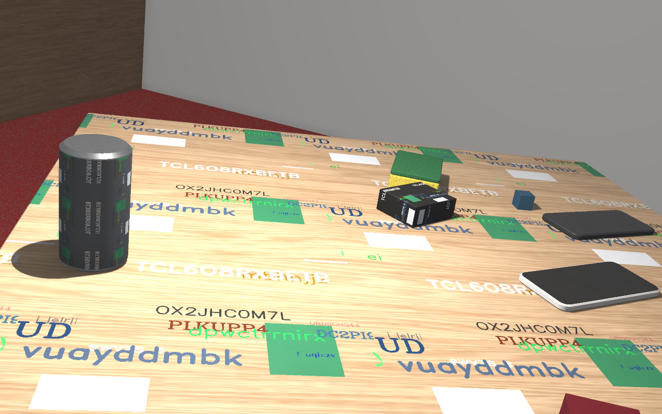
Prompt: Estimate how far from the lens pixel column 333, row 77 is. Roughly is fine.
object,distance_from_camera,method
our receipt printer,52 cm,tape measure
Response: 416 cm

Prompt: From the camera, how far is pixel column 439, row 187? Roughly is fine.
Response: 107 cm

